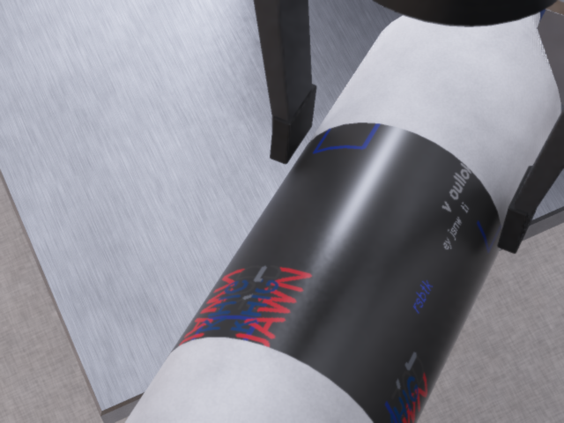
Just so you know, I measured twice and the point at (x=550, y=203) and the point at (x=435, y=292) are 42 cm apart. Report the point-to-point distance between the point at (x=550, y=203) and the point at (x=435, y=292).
42 cm

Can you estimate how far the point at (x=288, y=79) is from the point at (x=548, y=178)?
12.3 cm

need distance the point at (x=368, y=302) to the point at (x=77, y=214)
45.9 cm

